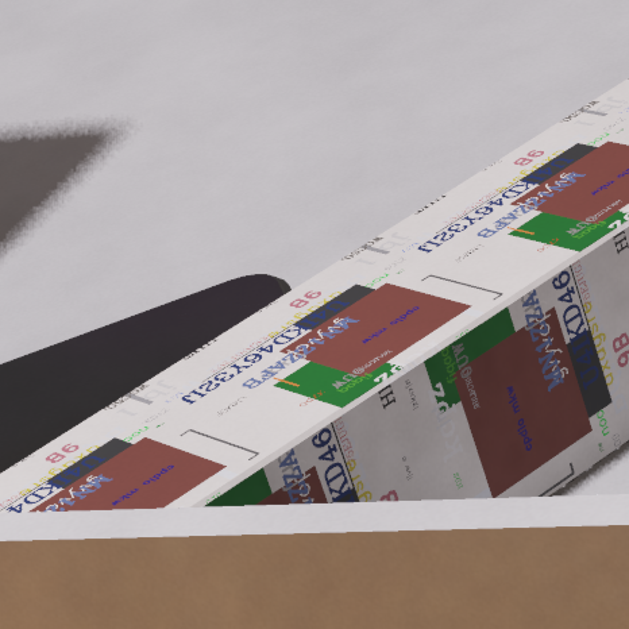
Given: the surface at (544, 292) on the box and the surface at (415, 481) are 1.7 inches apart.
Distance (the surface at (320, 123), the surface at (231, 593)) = 13.8 inches.
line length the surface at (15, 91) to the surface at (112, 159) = 3 inches.
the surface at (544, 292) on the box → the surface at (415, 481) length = 1.7 inches.
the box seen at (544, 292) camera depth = 24.8 inches.
